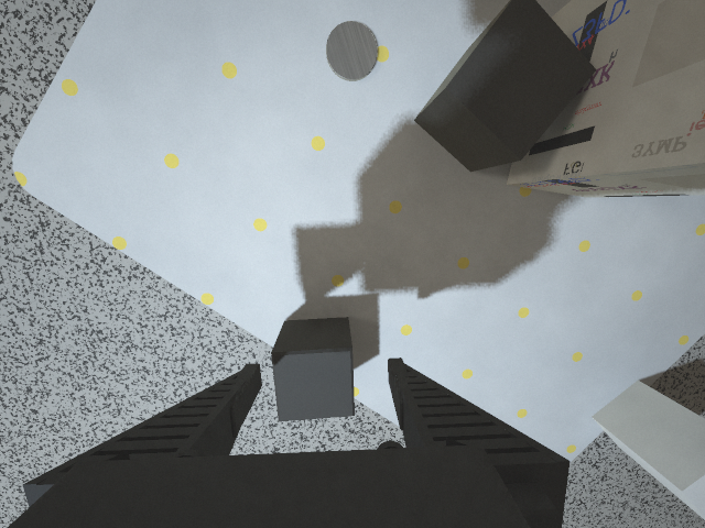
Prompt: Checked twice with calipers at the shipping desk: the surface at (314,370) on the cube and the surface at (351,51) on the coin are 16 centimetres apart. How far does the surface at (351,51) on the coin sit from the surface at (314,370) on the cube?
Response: 16 centimetres

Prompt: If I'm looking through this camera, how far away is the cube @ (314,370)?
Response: 13.3 centimetres

